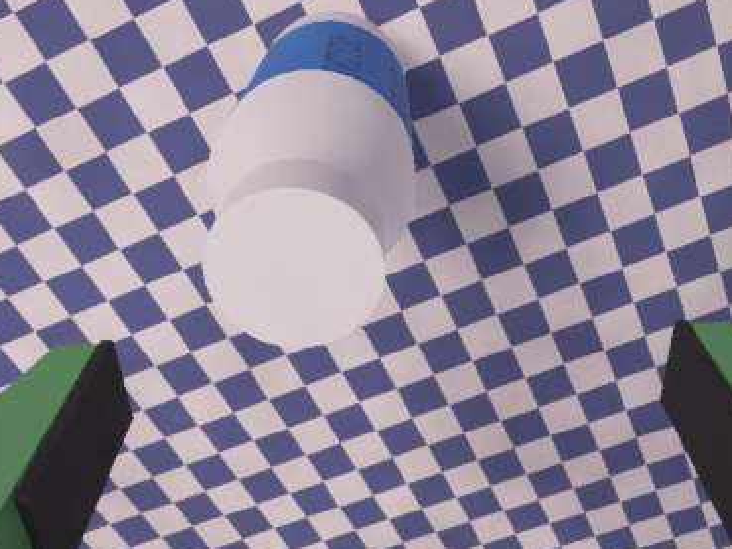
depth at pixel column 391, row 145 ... 146 mm
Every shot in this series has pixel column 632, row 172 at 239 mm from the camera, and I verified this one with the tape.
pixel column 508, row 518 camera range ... 314 mm
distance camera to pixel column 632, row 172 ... 239 mm
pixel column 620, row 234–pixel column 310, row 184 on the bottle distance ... 161 mm
